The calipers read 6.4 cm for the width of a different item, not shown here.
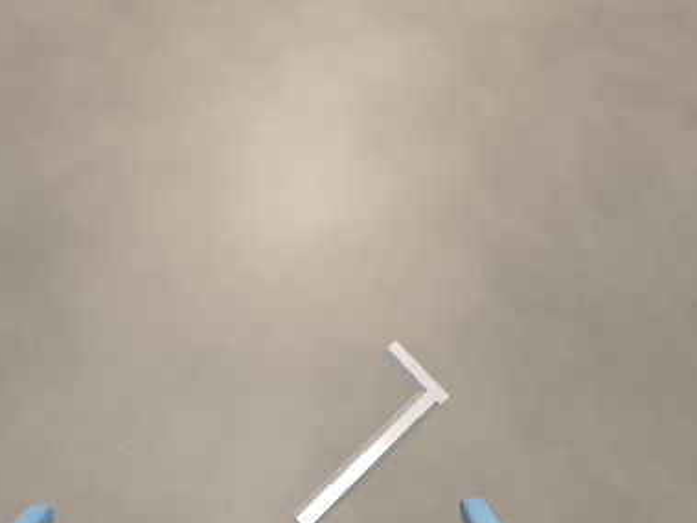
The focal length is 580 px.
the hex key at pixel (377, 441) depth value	17.9 cm
